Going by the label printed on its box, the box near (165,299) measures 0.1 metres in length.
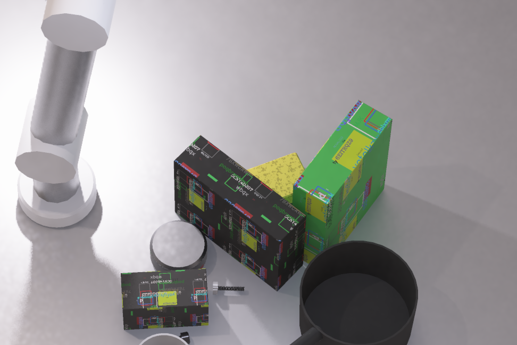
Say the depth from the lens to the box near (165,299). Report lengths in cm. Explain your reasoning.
Actual size = 10.0 cm (your figure)
Edge pixels: (122, 301), (207, 296)
Size in pixels = √((207 − 122)² + (301 − 296)²) = 85 px
Focal length ≈ 2550 px
Distance from the camera = focal length × actual size ÷ size in pixels = 2550 × 10.0 ÷ 85 = 300.0 cm
